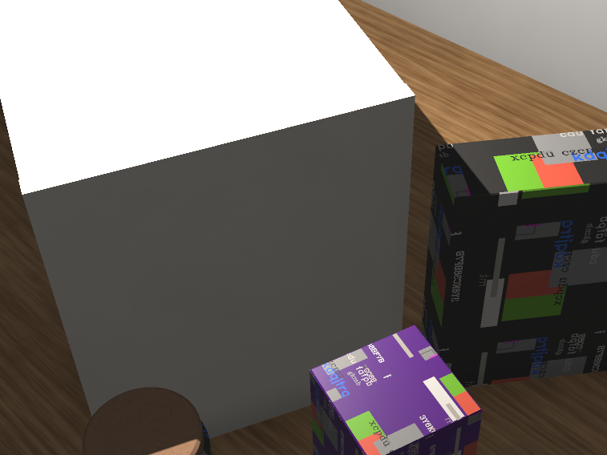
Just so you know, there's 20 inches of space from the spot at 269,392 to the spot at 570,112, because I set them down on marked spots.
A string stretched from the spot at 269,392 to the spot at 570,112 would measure 20 inches.
